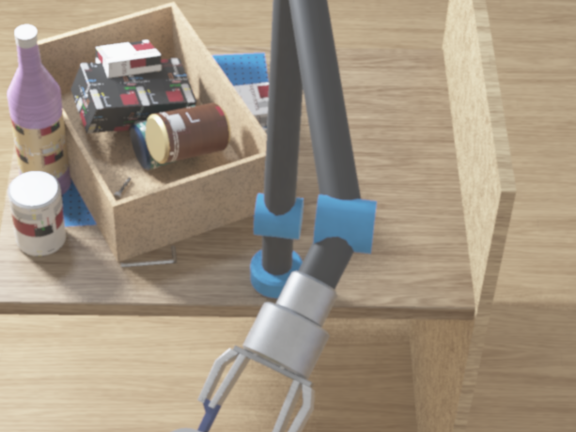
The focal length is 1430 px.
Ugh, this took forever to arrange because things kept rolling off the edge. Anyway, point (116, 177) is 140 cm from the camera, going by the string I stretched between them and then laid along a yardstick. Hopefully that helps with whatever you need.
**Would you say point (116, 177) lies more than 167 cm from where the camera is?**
No.

